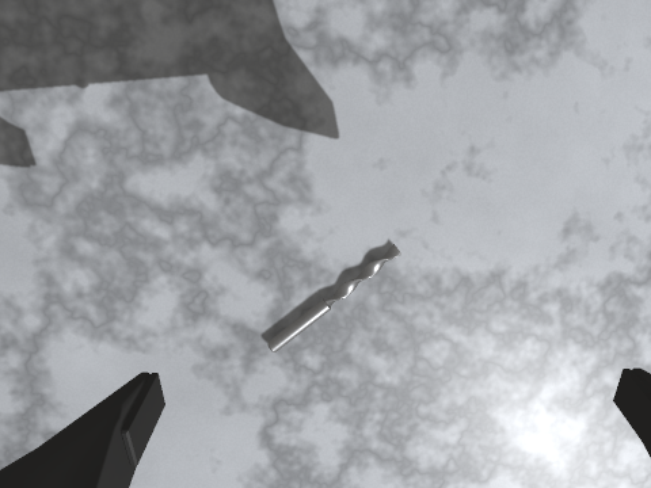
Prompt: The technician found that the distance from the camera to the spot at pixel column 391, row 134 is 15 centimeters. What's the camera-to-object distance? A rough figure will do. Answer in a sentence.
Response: The distance between the lens and the spot at pixel column 391, row 134 is 15 centimeters.

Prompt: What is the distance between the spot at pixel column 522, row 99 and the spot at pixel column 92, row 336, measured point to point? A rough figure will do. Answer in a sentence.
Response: In the real scene, the spot at pixel column 522, row 99 and the spot at pixel column 92, row 336 are separated by 16 centimeters, point to point.

